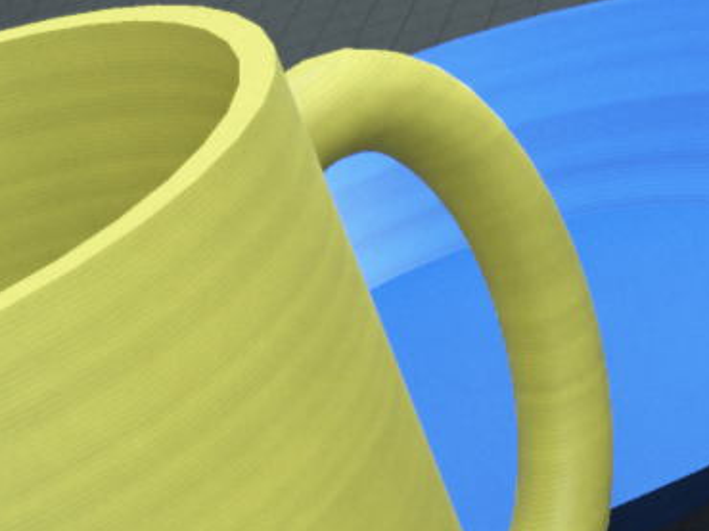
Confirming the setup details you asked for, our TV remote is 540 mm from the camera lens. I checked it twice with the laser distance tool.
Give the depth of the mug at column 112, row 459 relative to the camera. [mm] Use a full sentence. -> The scene depth at the mug at column 112, row 459 is 203 mm.
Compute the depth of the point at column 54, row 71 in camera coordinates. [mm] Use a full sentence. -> The point at column 54, row 71 is at a depth of 257 mm.
